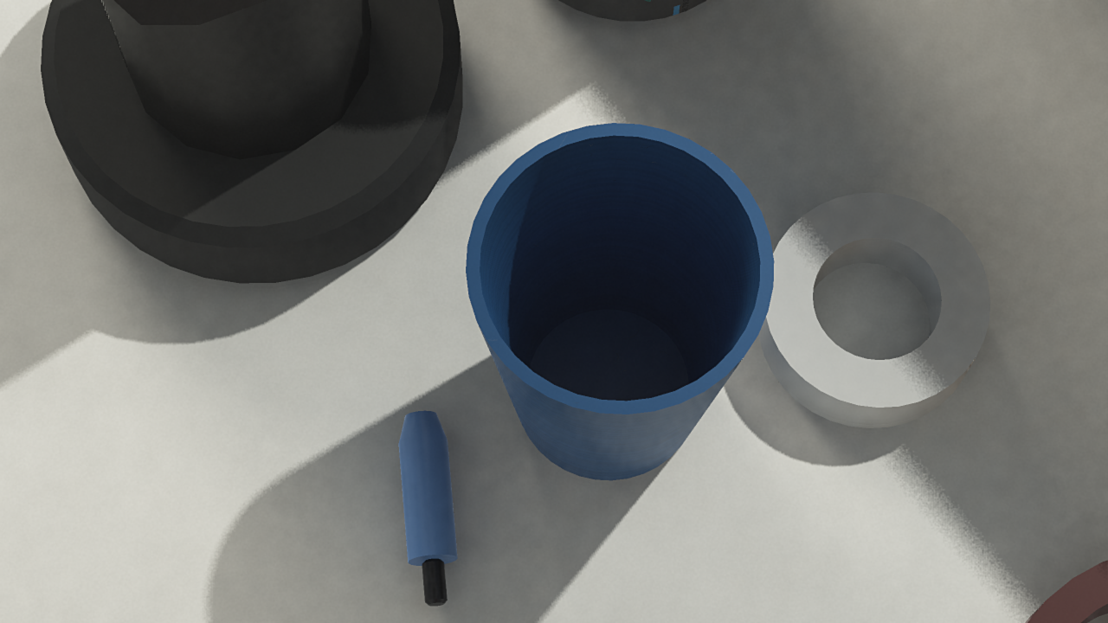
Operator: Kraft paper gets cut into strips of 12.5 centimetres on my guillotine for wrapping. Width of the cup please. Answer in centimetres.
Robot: I'd estimate 6.6 centimetres.
